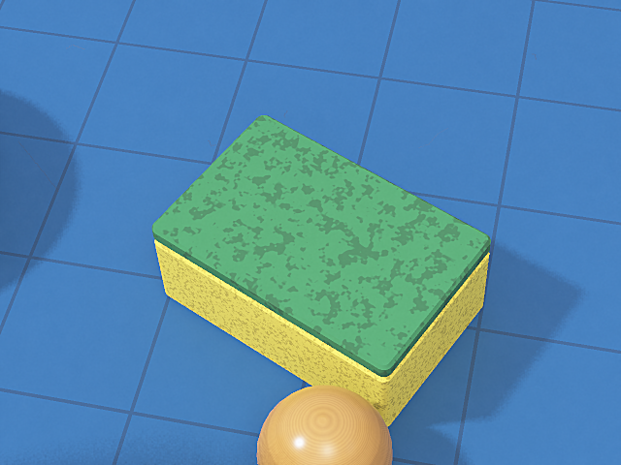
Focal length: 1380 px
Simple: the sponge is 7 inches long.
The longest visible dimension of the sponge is 7 inches.
